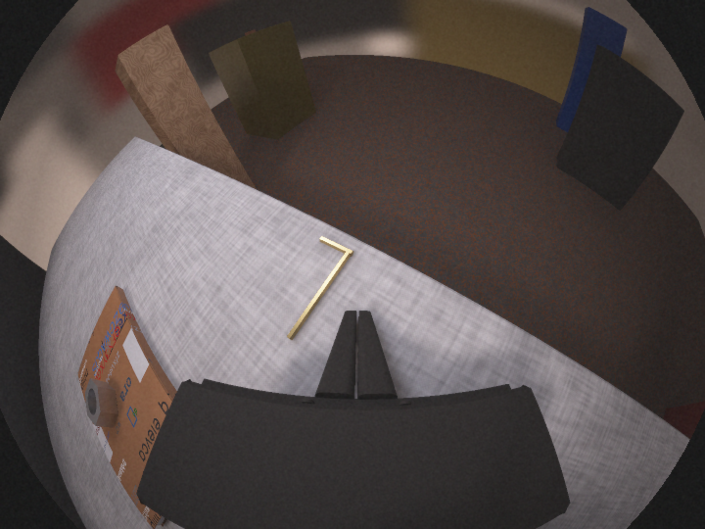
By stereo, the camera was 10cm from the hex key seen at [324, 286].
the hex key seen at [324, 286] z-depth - 10cm.
